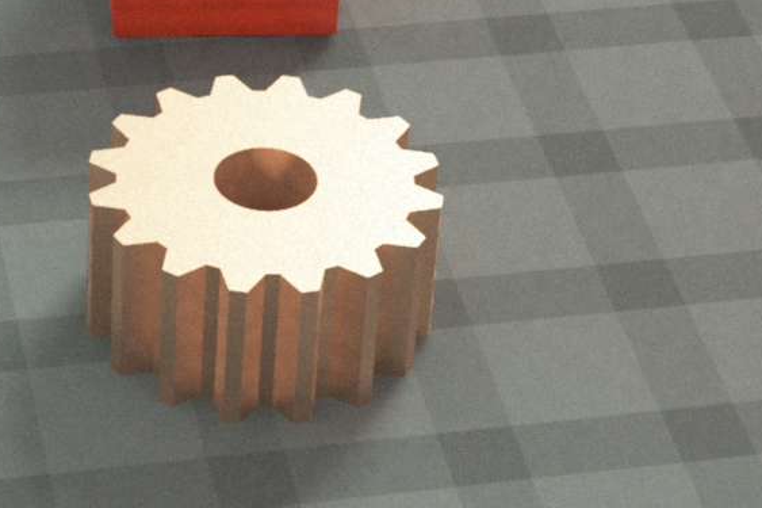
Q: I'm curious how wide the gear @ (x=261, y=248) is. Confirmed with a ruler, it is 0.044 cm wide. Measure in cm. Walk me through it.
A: 0.044 cm can't be right, so I'll go by the picture.
Depth ≈ 40.0 cm
Edge pixels: (88, 246), (436, 253)
Span in the image = √((436 - 88)² + (253 - 246)²) = 348 px
Focal length ≈ 3180 px
Actual span = depth × span in the image / focal length = 40.0 × 348 / 3180 = 4.4 cm
